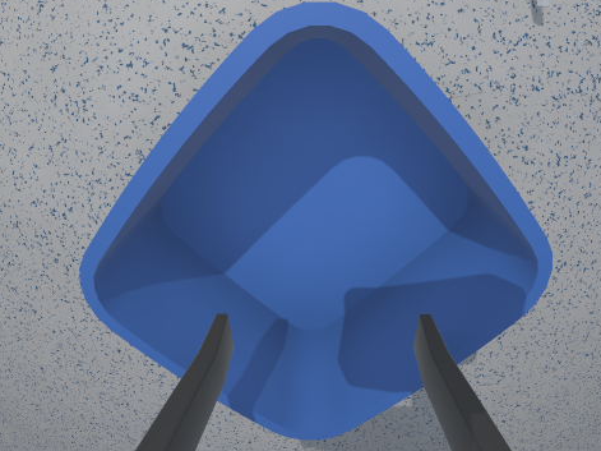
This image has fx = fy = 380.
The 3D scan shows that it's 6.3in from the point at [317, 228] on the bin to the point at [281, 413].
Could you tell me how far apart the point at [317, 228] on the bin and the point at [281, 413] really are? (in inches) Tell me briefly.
Based on your figure, 6.3in.
